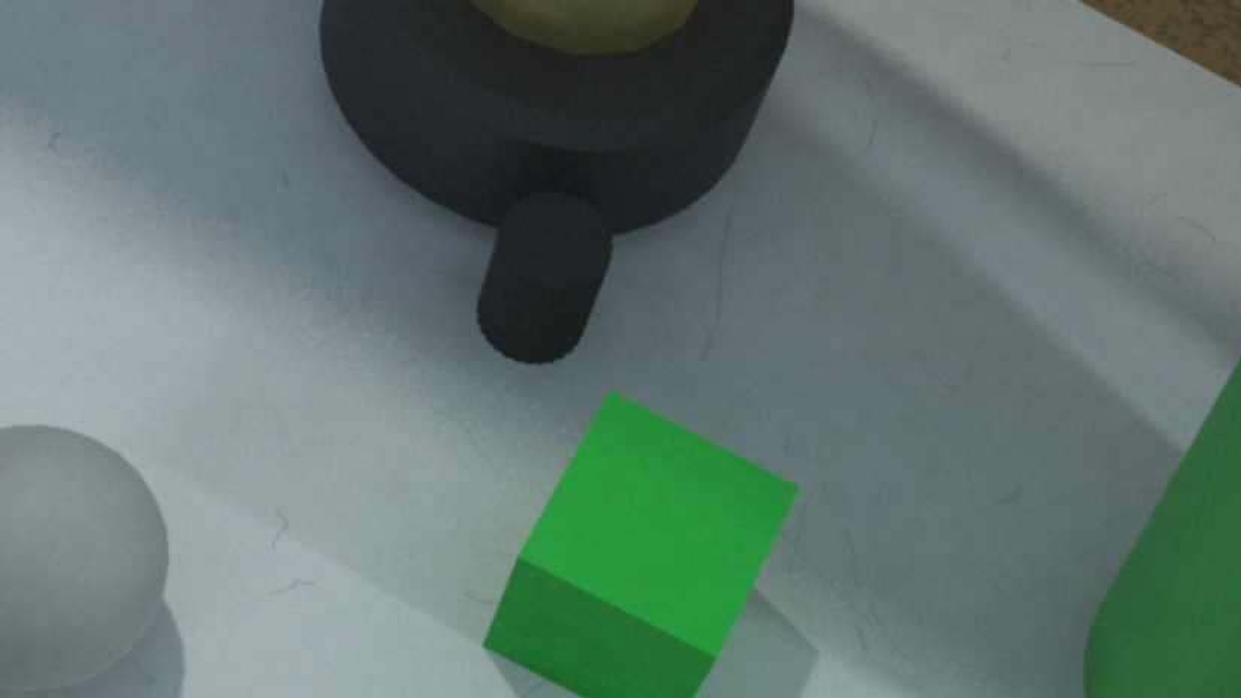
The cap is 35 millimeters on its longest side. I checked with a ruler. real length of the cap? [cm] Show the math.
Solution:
Physical size ≈ 3.5 cm (your figure)
No estimate is needed, so the answer is 3.5 cm.
